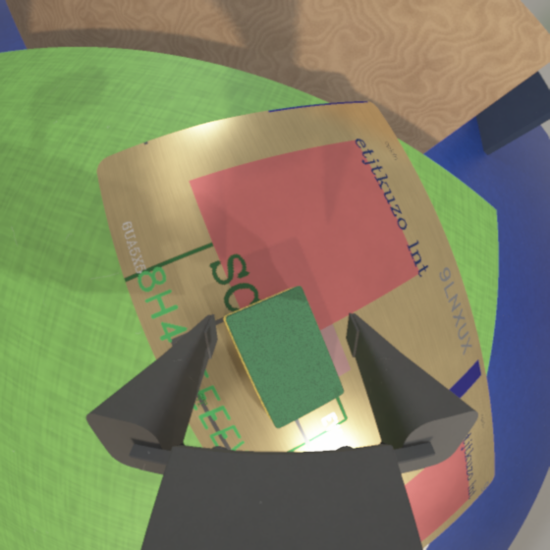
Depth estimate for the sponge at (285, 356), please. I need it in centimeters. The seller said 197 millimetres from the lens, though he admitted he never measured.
17.5

